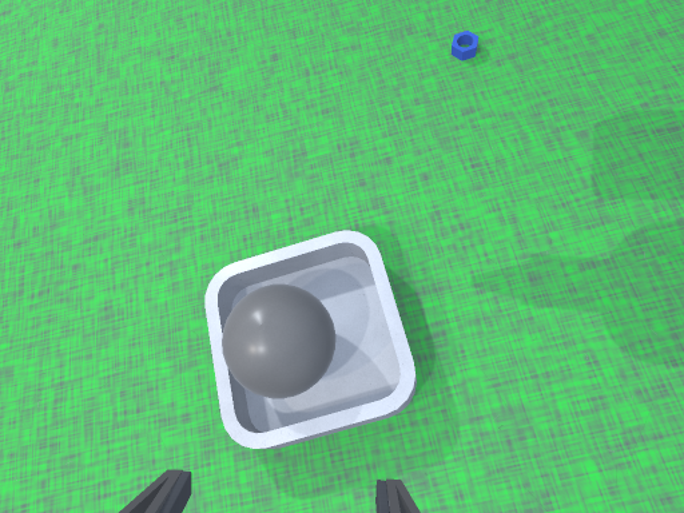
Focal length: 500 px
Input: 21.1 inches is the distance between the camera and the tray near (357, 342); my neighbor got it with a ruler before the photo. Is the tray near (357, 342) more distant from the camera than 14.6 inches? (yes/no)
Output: yes
